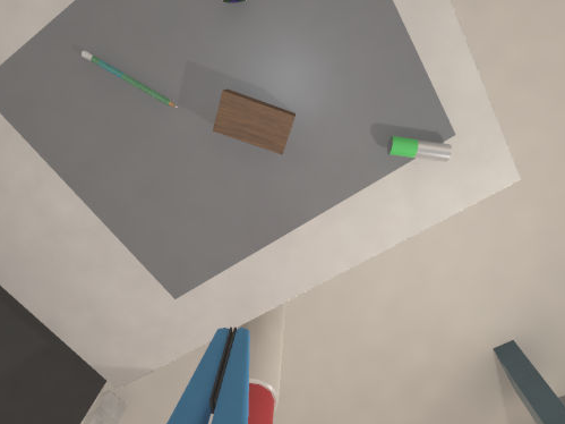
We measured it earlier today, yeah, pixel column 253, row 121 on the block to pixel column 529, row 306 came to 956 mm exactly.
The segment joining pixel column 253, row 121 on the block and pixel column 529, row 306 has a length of 956 mm.
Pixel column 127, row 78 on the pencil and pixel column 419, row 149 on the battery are 240 mm apart.
